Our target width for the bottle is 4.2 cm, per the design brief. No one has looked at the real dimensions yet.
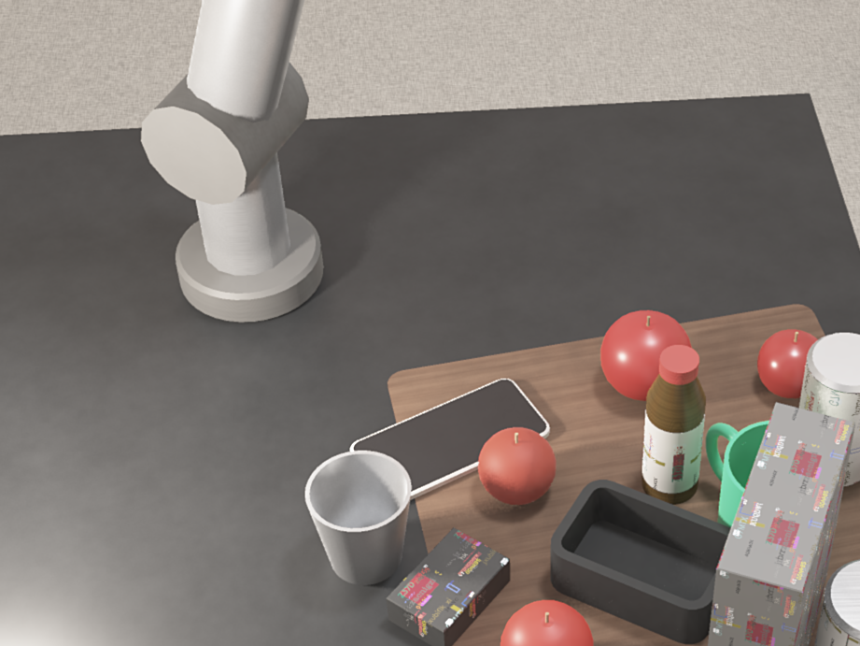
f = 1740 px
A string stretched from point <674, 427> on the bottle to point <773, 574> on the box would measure 26.1 cm.
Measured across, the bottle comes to 4.5 cm.
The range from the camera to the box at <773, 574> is 111.3 cm.
